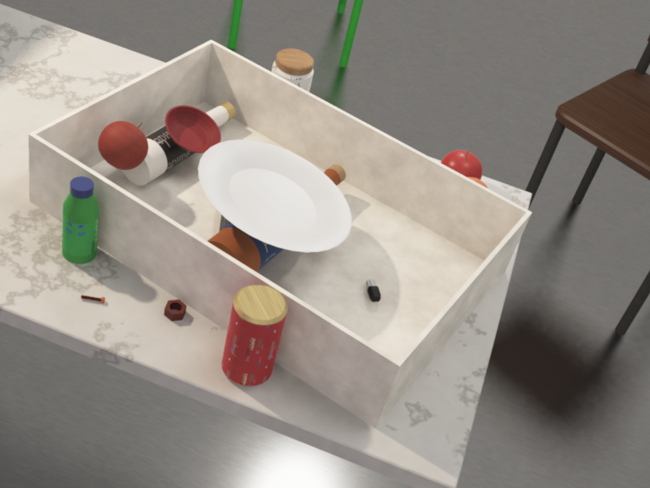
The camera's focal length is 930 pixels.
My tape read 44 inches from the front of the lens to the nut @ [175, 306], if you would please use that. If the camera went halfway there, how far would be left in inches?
22
